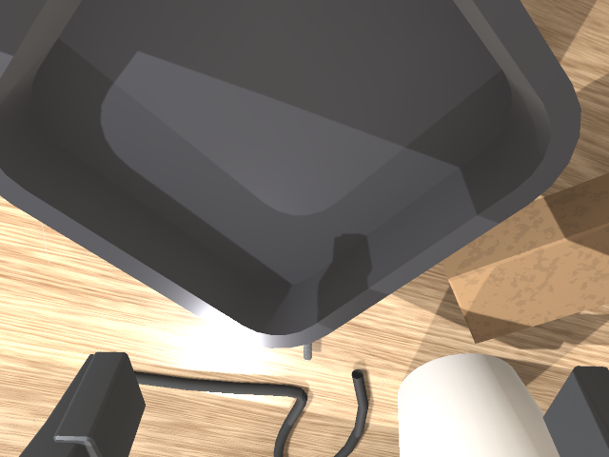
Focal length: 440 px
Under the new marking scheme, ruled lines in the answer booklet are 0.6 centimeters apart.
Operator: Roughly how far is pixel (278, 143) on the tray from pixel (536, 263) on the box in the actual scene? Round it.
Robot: 9 centimeters
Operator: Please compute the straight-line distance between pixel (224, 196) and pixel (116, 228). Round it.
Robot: 4 centimeters
